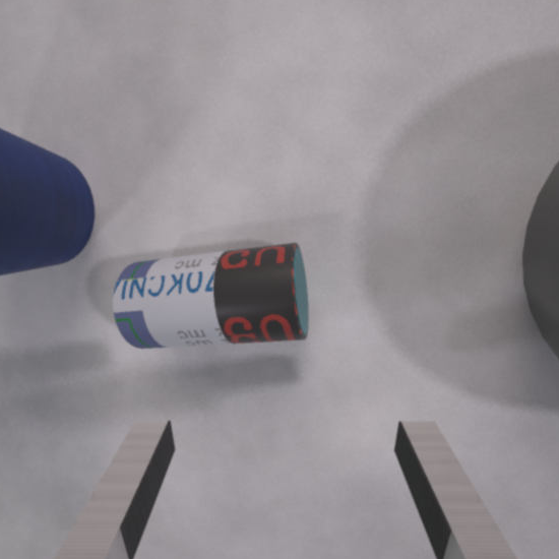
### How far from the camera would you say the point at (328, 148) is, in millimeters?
Approximately 113 mm.

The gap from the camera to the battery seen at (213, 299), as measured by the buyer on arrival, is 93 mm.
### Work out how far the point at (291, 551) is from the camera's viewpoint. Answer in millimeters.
Approximately 133 mm.

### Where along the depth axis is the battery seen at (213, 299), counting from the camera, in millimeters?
93 mm.

